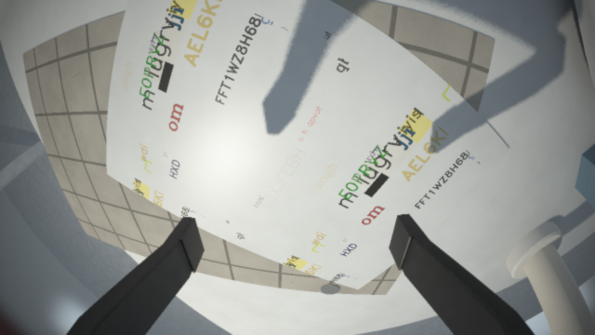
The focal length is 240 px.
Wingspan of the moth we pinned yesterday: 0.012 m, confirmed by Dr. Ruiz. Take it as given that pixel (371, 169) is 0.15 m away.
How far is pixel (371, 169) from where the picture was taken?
It's 0.15 m.
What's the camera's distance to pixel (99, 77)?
0.129 m.
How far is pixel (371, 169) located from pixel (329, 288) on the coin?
I get 0.147 m.
